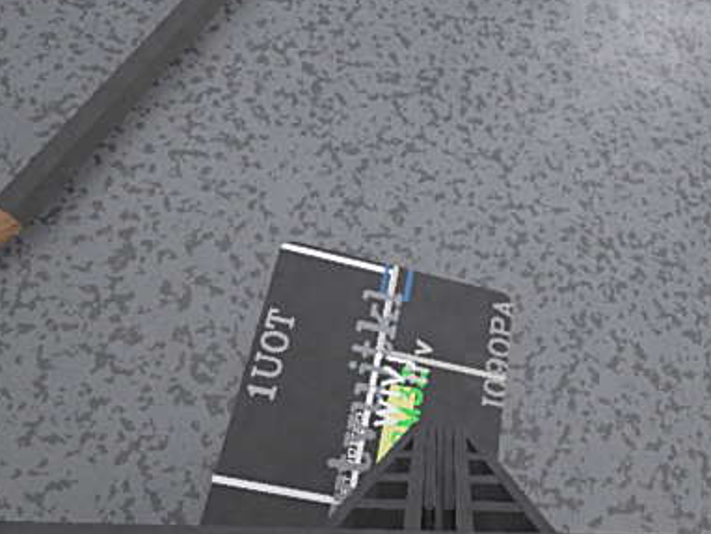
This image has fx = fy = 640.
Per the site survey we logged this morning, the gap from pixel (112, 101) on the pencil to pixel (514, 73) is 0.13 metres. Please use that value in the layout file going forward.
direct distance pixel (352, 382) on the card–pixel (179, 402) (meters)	0.042
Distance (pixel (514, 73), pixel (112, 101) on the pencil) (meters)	0.13
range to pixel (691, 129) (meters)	0.224
